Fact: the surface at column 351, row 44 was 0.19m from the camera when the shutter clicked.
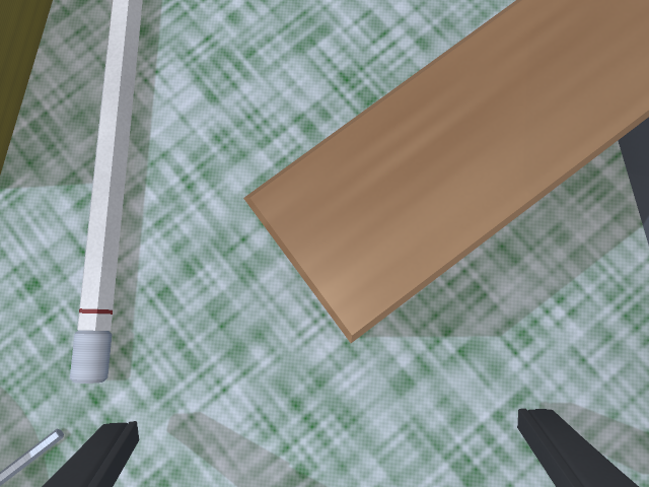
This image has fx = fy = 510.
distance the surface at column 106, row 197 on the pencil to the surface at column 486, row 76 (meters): 0.126
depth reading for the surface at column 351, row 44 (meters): 0.19
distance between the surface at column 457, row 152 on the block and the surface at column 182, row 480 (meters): 0.135
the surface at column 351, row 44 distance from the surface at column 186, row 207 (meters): 0.086
